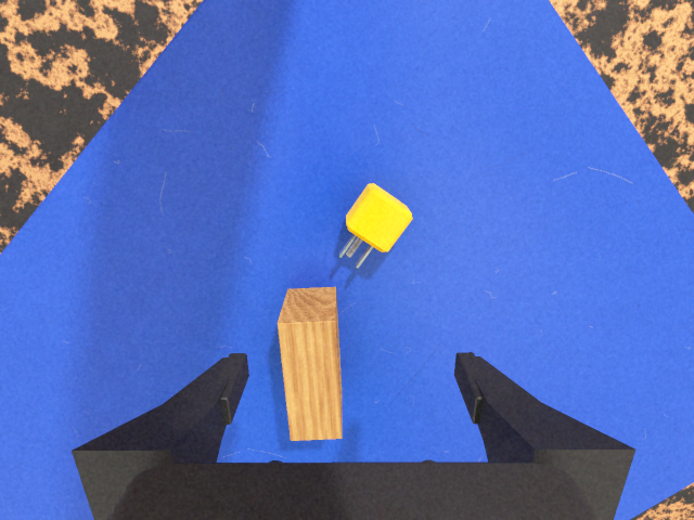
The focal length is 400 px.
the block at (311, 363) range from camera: 244 millimeters
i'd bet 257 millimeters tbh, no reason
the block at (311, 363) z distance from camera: 244 millimeters
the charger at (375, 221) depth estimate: 236 millimeters
